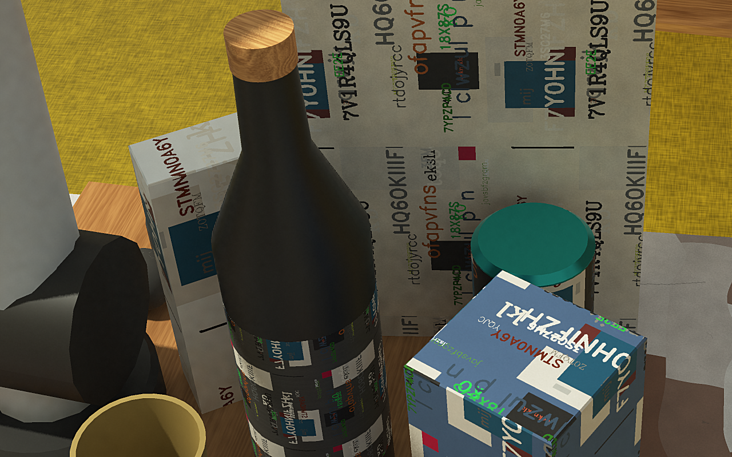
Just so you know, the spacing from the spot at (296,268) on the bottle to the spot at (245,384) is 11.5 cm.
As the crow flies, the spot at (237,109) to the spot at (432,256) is 28.2 cm.
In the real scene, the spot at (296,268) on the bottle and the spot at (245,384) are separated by 11.5 cm, point to point.
